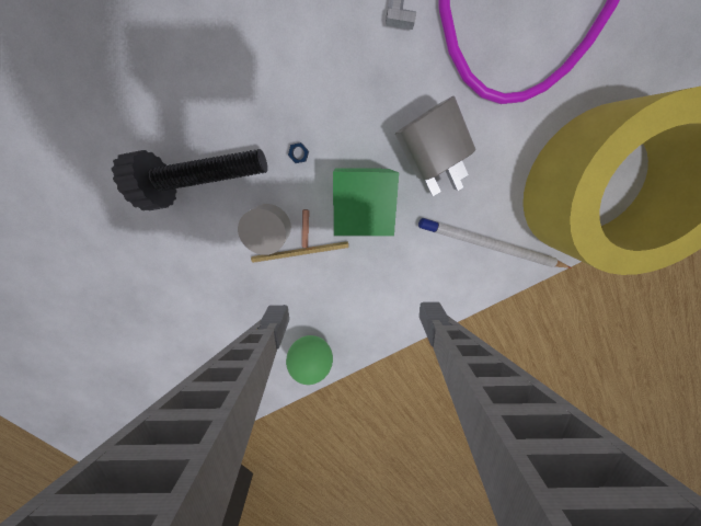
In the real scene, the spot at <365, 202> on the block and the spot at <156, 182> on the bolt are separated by 14 centimetres, point to point.
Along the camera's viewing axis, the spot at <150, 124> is 18.4 centimetres out.
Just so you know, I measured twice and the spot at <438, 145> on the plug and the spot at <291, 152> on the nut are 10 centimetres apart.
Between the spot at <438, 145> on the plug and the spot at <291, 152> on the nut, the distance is 10 centimetres.
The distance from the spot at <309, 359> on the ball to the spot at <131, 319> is 17.6 centimetres.
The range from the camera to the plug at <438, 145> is 16.2 centimetres.
